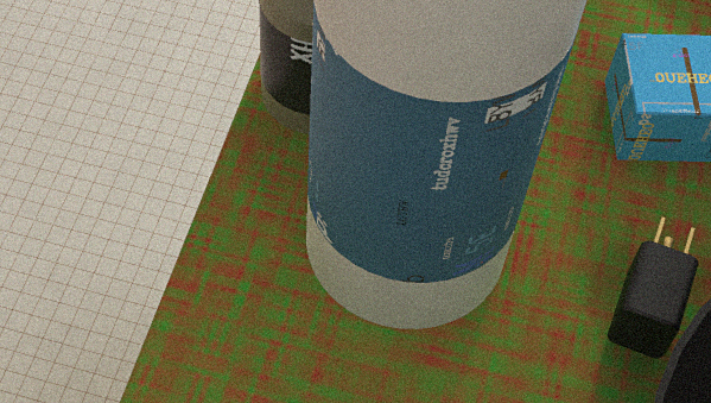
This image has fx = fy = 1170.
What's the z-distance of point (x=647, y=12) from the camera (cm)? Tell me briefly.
59.9 cm or so.
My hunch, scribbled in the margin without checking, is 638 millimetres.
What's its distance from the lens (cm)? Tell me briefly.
59.9 cm.
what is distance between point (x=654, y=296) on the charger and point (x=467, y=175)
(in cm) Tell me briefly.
About 11.9 cm apart.
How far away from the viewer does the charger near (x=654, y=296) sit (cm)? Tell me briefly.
Roughly 47.3 cm.
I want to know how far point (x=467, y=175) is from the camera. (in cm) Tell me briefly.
Looks like 40 cm.
